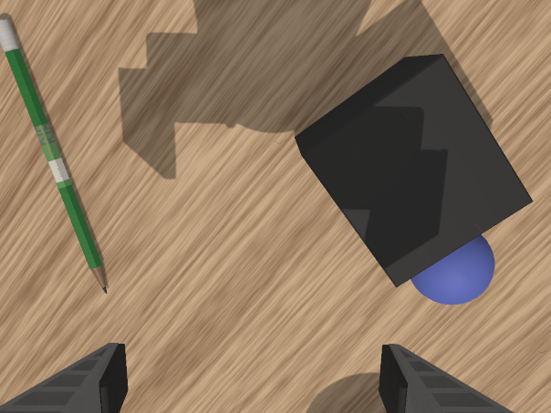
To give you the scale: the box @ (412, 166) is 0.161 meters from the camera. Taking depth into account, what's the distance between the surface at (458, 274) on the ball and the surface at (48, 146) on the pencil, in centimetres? Going straight from the surface at (458, 274) on the ball to the surface at (48, 146) on the pencil covers 16.3 cm.
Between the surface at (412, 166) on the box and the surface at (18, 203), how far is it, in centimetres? The vector from the surface at (412, 166) on the box to the surface at (18, 203) has a length of 15.9 cm.
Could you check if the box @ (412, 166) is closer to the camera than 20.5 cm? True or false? true
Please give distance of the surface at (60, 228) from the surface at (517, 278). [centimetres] Taking depth into account, the surface at (60, 228) and the surface at (517, 278) are 19.6 cm apart.
